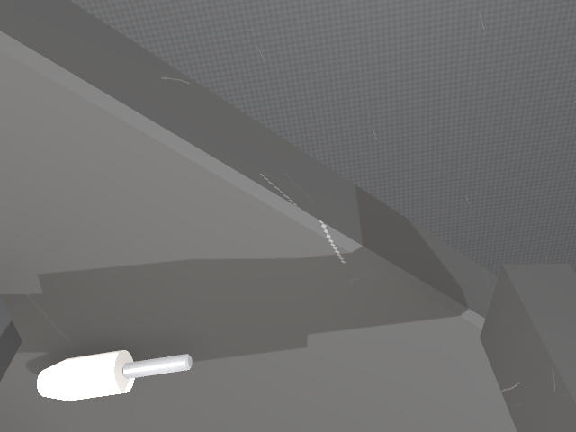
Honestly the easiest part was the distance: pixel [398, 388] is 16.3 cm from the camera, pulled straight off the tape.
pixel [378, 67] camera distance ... 116.7 cm
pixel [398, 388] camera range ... 16.3 cm
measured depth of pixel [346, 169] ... 133.9 cm
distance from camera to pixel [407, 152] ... 130.6 cm
